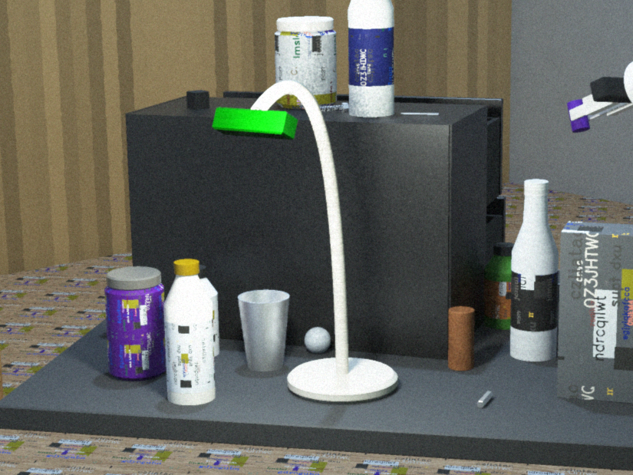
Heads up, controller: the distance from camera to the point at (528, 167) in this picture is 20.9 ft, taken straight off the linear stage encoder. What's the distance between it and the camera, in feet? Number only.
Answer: 20.9
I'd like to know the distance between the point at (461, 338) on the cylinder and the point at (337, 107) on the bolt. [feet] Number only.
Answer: 1.2
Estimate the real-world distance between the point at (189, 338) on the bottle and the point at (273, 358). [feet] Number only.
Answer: 0.6
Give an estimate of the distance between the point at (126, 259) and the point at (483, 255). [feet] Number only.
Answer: 10.7
